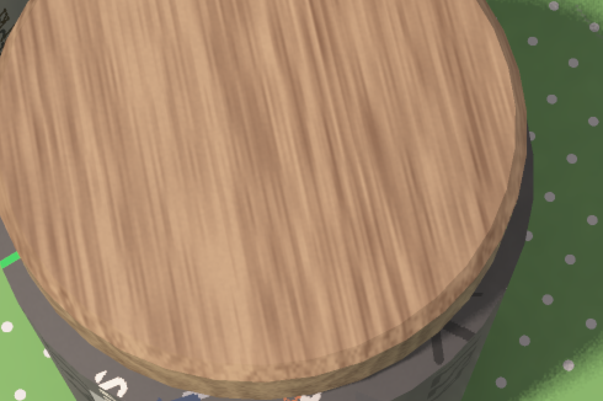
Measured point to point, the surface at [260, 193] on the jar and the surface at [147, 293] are 22 mm apart.
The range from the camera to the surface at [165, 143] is 231 mm.
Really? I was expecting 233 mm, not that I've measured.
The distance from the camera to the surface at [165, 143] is 231 mm.
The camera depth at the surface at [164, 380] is 230 mm.
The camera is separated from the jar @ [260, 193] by 228 mm.
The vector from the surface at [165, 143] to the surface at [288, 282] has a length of 28 mm.
